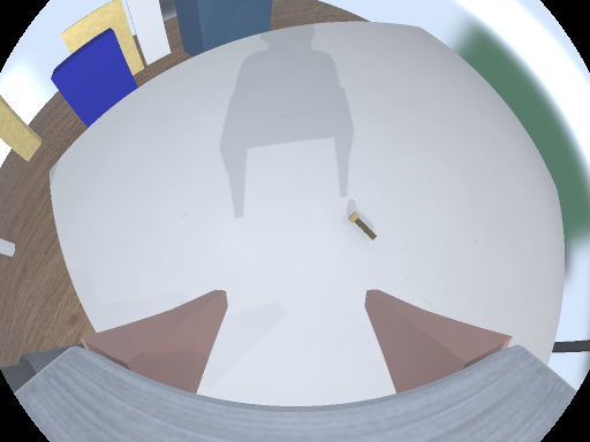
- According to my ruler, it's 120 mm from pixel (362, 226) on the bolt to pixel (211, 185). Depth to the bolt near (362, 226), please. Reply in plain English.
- The depth of the bolt near (362, 226) is 150 mm.
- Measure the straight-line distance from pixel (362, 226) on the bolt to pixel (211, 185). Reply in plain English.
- Taking depth into account, pixel (362, 226) on the bolt and pixel (211, 185) are 120 mm apart.
